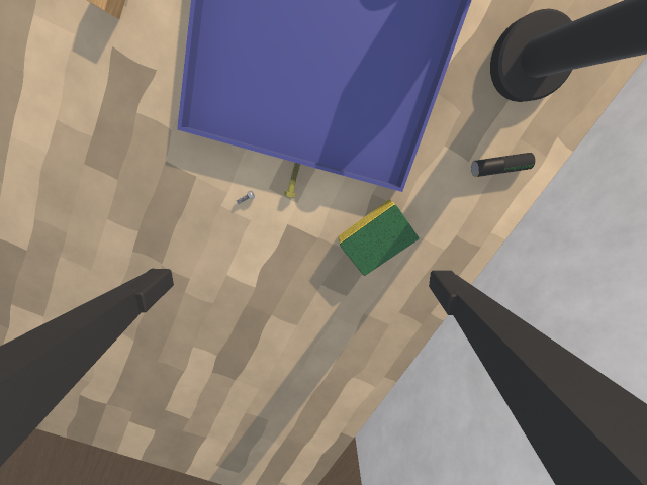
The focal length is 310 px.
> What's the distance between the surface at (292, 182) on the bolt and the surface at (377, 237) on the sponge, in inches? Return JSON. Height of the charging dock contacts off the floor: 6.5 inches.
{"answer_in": 5.1}
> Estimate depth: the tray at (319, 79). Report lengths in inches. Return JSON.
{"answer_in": 14.1}
